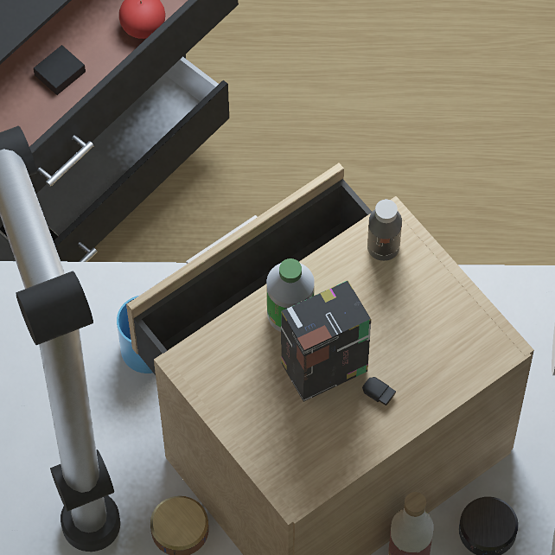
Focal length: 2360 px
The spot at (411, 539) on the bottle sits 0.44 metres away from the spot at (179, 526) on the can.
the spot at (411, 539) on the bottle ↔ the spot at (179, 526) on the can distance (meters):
0.44
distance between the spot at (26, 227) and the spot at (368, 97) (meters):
2.2
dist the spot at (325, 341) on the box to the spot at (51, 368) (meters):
0.48
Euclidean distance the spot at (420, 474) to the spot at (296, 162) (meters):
1.59
